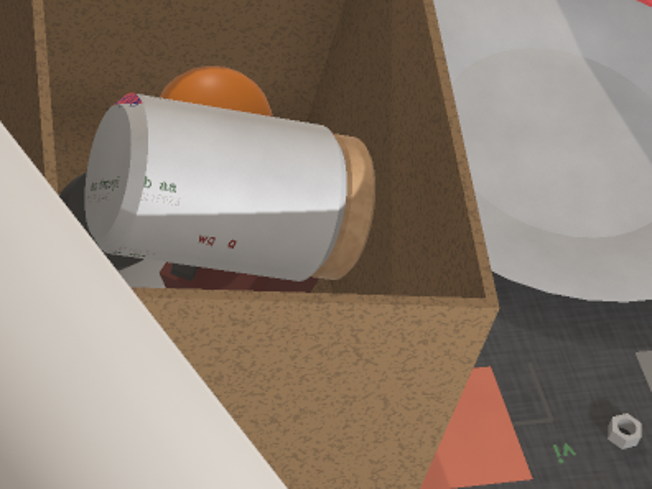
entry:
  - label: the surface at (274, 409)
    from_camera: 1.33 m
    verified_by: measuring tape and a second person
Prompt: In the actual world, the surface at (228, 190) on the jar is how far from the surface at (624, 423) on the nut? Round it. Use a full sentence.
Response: The direct distance between the surface at (228, 190) on the jar and the surface at (624, 423) on the nut works out to 0.38 m.

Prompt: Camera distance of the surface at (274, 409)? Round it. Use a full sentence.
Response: Relative to the camera, the surface at (274, 409) sits at a depth of 1.33 m.

